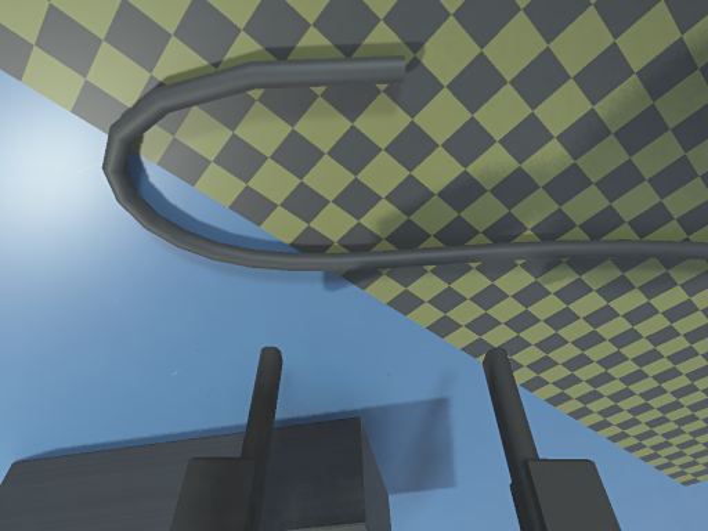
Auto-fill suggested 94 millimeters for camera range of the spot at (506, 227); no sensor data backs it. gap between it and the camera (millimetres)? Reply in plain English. The spot at (506, 227) sits 132 millimeters from the camera.
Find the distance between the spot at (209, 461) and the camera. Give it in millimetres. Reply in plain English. The range from the camera to the spot at (209, 461) is 102 millimeters.
